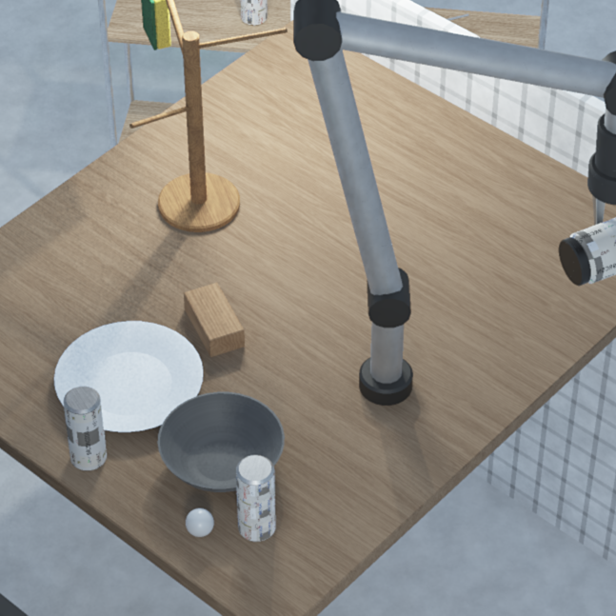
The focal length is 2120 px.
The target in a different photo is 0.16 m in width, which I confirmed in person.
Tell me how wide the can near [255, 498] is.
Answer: roughly 0.05 m
